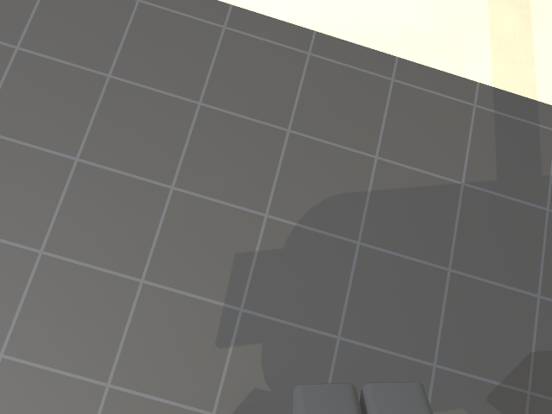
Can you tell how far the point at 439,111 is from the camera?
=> 237mm
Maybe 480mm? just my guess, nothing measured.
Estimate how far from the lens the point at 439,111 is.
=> 237mm
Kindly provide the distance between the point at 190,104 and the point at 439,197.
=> 97mm
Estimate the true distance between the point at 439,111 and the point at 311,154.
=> 55mm
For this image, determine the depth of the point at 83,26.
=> 220mm
